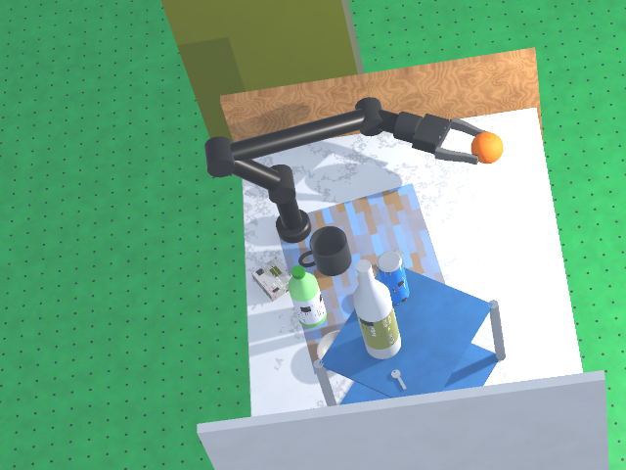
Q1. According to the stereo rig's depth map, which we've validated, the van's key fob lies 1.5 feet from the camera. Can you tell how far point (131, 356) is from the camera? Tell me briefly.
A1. The camera is separated from point (131, 356) by 15.4 feet.

